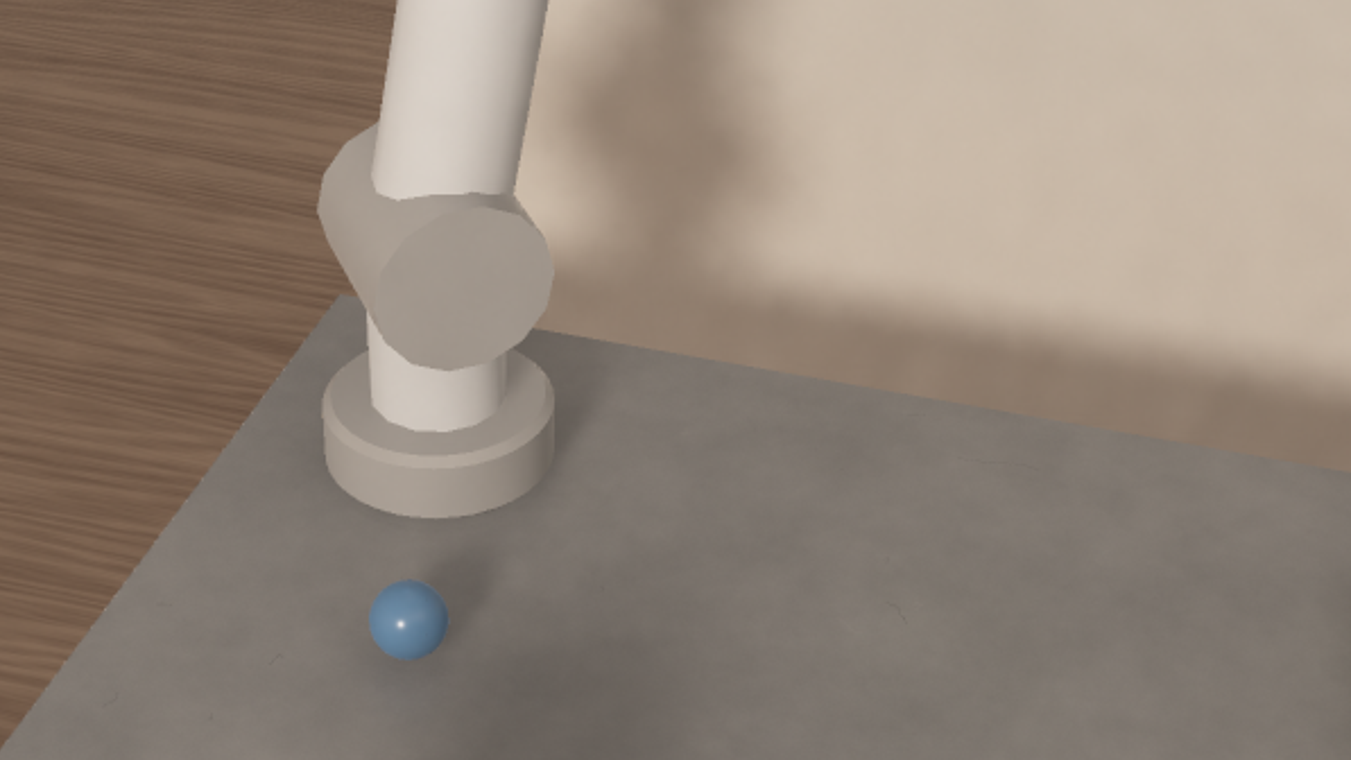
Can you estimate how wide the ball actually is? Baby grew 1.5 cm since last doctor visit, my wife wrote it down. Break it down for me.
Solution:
Depth ~ 98.6 cm
Opposite edges: (369, 619), (446, 619)
Span in the image = 446 - 369 = 77 px
Focal length ~ 2440 px
True span = depth * span in the image / focal length = 98.6 * 77 / 2440 = 3.1 cm
